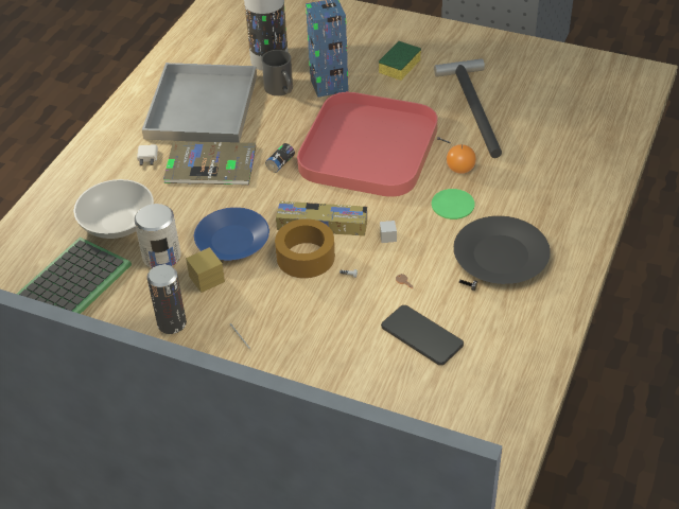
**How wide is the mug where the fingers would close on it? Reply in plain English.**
Just about 0.06 meters.

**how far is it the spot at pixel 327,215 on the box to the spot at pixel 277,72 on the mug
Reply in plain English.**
It's about 0.44 meters.

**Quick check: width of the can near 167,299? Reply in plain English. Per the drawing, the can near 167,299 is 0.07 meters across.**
The answer is 0.07 meters.

